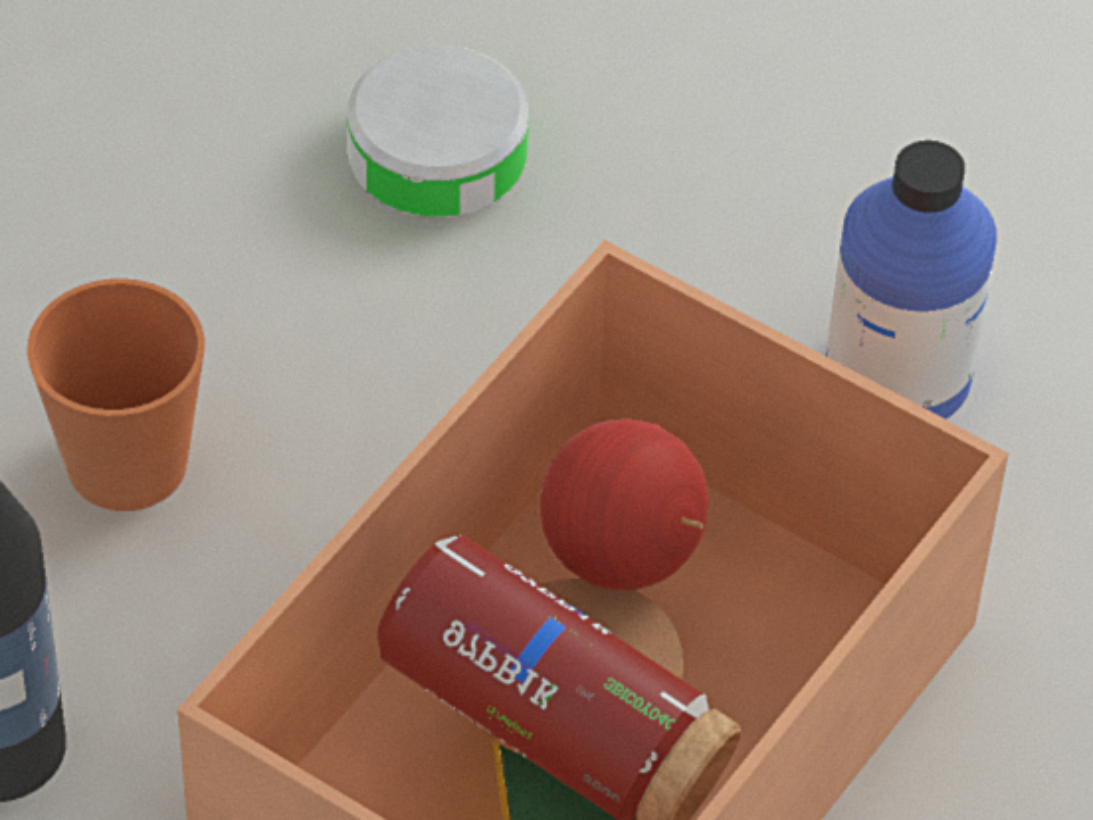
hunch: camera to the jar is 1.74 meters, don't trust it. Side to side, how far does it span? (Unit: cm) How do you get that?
Depth ≈ 160.2 cm
Edge pixels: (515, 748), (597, 624)
Apparent size = sqrt((597 - 515)^2 + (748 - 624)^2) = 149 px
Focal length ≈ 4010 px
True size = depth * apparent size / focal length = 160.2 * 149 / 4010 = 6.0 cm
